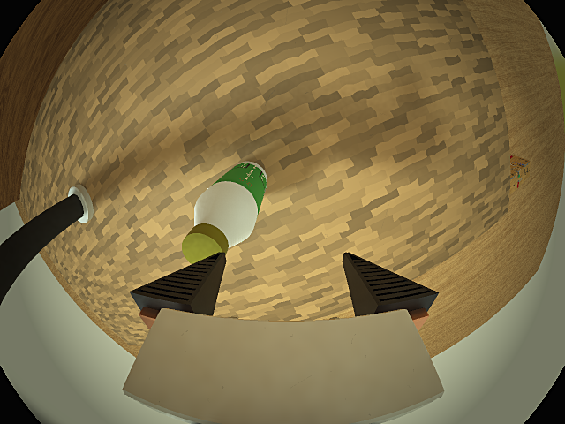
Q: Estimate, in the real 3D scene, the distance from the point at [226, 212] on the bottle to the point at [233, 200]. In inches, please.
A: Approximately 0.5 inches.
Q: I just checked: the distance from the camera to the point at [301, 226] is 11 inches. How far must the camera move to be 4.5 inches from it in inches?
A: That comes to 6.5 inches.
